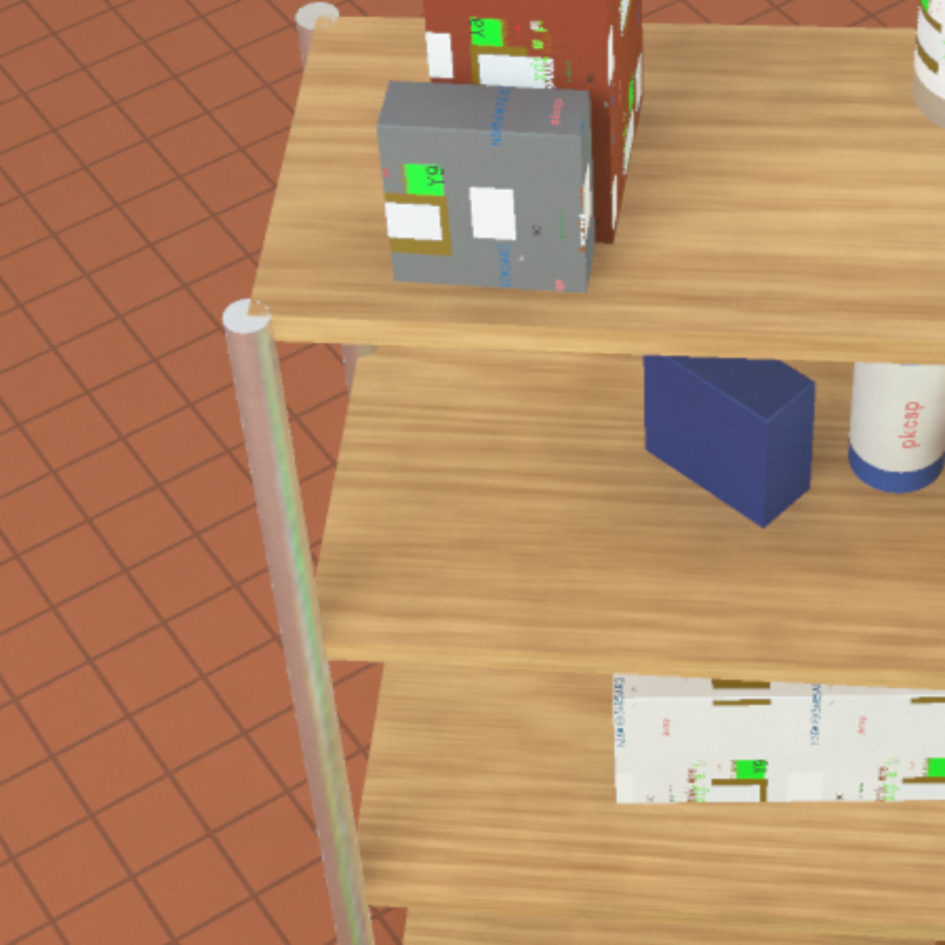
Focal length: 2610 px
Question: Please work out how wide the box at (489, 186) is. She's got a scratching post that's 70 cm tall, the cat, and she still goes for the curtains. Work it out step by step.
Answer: Depth ≈ 99.0 cm
Edges: (383, 181), (593, 192)
Apparent size = sqrt((593 - 383)^2 + (192 - 181)^2) = 210 px
Actual size = depth * apparent size / focal length = 99.0 * 210 / 2610 = 8.0 cm
